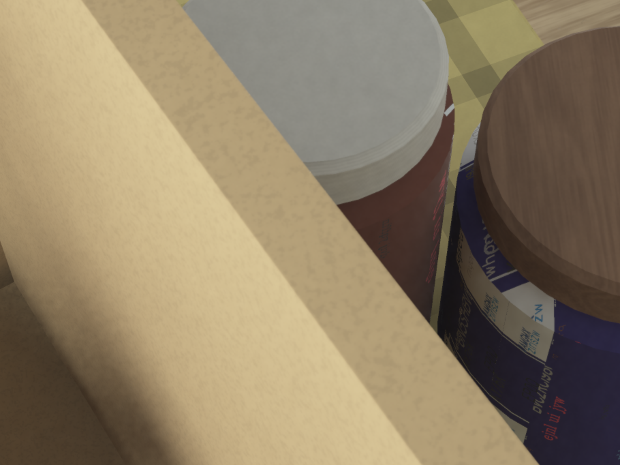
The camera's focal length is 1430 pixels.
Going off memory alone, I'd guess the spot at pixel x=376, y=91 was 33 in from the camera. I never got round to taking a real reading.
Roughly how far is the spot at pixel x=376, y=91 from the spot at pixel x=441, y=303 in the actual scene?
4.2 in
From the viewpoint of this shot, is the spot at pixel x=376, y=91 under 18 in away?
yes
